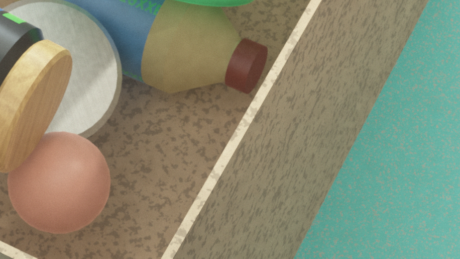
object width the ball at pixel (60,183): 0.052 m.
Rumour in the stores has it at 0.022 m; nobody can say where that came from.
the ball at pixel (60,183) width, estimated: 0.052 m.
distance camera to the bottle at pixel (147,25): 0.769 m.
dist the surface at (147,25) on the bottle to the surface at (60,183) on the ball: 0.123 m.
